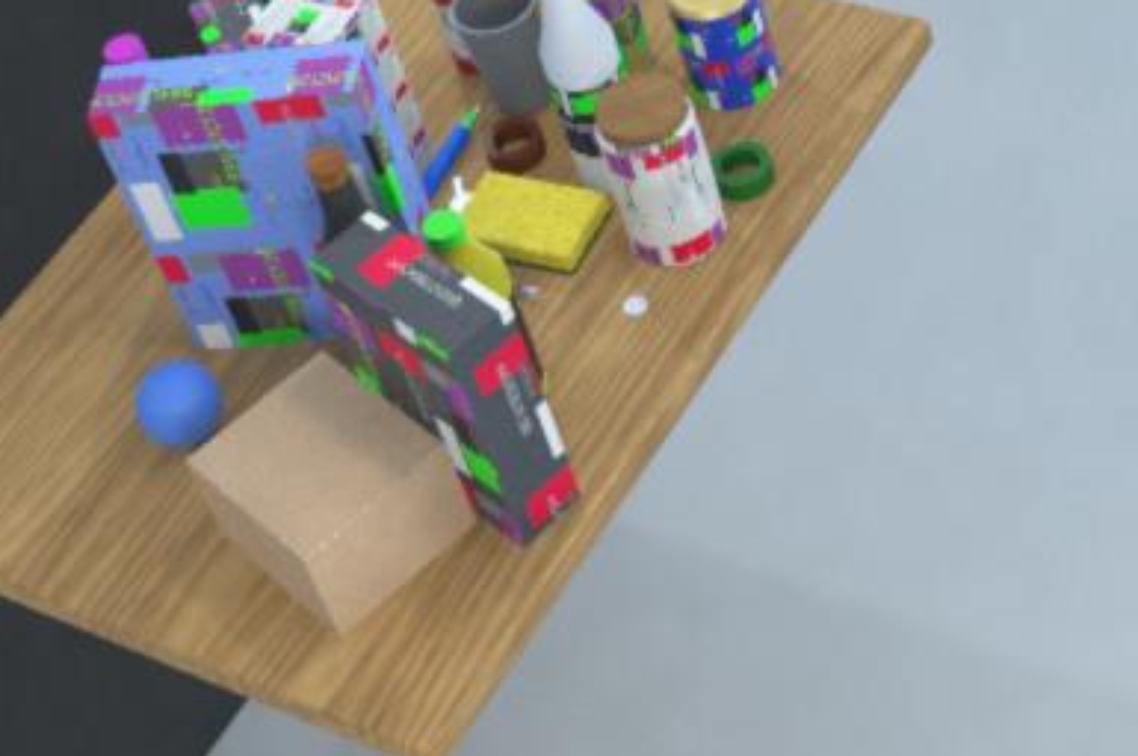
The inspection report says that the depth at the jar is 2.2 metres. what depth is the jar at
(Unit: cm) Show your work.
Depth ≈ 220.0 cm (as stated)
Answer: 220.0 cm
